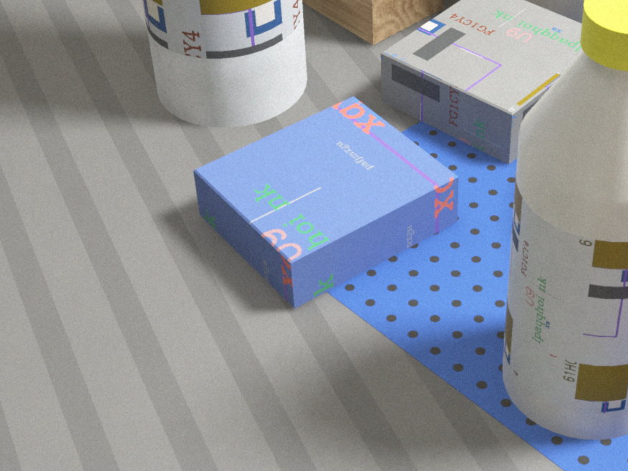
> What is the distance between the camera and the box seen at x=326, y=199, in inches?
21.1 inches.
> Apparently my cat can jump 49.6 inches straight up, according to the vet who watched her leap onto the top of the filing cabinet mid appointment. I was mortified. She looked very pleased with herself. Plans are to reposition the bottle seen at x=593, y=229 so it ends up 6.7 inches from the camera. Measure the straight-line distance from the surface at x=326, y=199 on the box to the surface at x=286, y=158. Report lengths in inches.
approx 1.3 inches
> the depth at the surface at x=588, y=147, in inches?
It's 15.4 inches away.
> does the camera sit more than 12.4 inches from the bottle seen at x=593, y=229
yes
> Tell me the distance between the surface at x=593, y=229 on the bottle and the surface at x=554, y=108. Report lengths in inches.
Looks like 1.6 inches.
